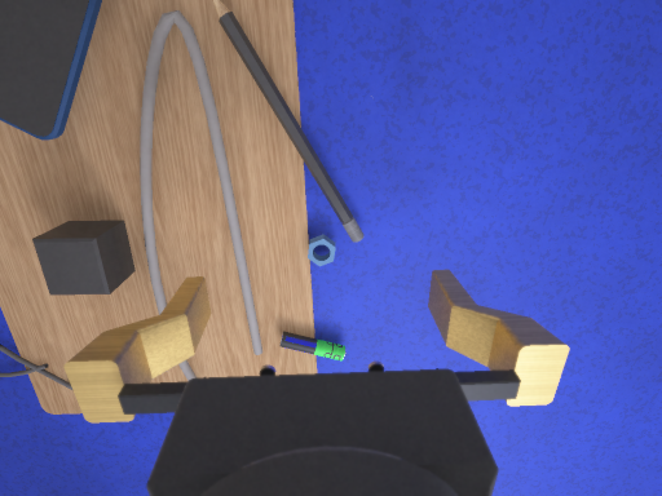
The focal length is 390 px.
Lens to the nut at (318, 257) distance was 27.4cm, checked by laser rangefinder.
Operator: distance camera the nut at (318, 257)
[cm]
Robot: 27.4 centimeters
